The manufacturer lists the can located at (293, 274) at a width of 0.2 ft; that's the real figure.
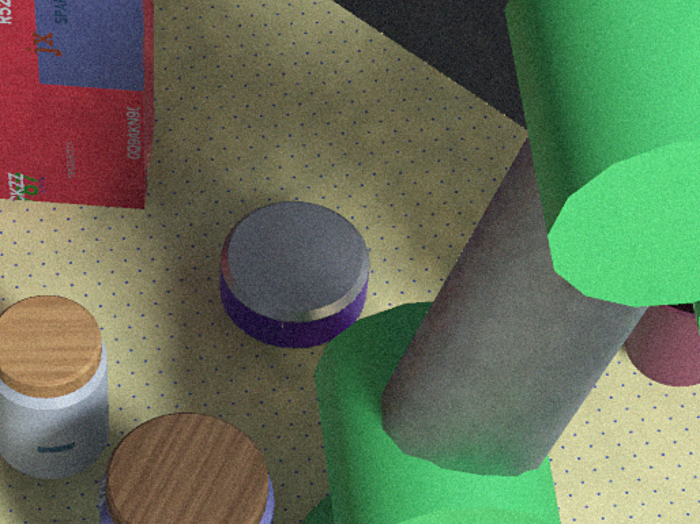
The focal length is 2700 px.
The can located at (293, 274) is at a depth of 3.6 ft.
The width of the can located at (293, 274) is 0.2 ft.
